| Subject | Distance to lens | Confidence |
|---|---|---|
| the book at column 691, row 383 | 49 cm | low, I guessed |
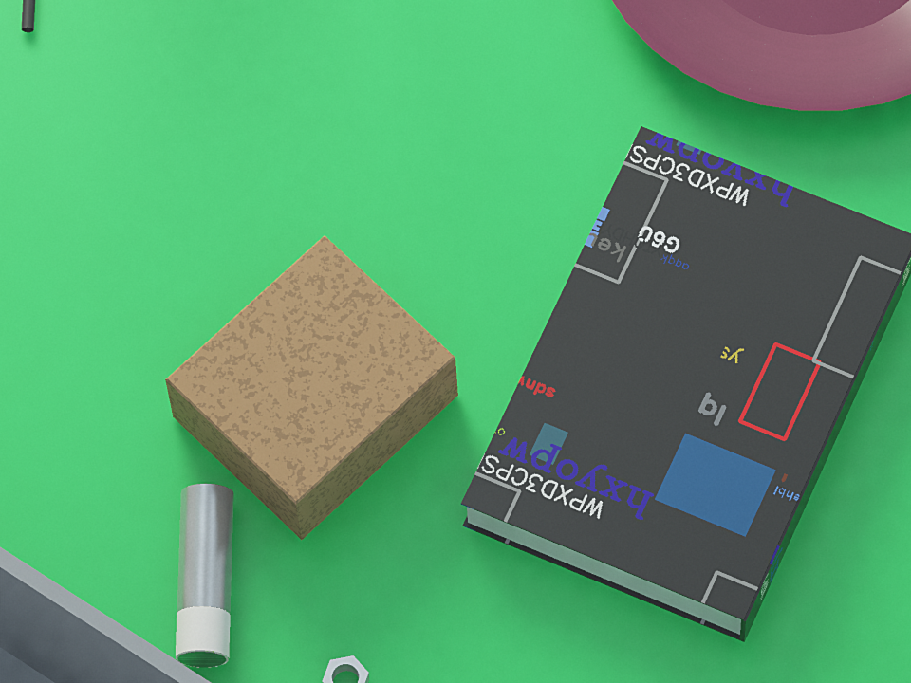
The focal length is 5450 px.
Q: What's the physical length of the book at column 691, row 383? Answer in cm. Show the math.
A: Distance from the camera ~ 217.4 cm
Opposite edges: (598, 582), (779, 182)
Size in pixels = sqrt((779 - 598)**2 + (582 - 182)**2) = 439 px
True size = distance from the camera * size in pixels / focal length = 217.4 * 439 / 5450 = 17.5 cm
